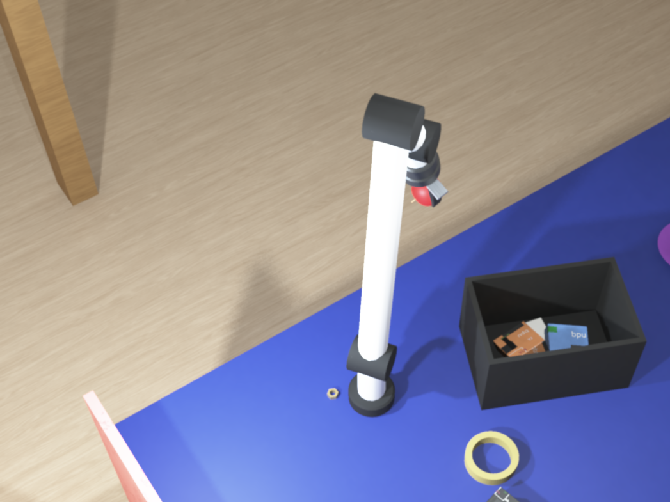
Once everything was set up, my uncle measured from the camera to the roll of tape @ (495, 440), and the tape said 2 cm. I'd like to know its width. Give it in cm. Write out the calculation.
2 cm can't be right, so I'll go by the picture.
Depth ≈ 197.7 cm
Edge pixels: (464, 458), (518, 458)
Apparent size = 518 − 464 = 54 px
Focal length ≈ 1060 px
Physical size = depth × apparent size ÷ focal length = 197.7 × 54 ÷ 1060 = 10.1 cm
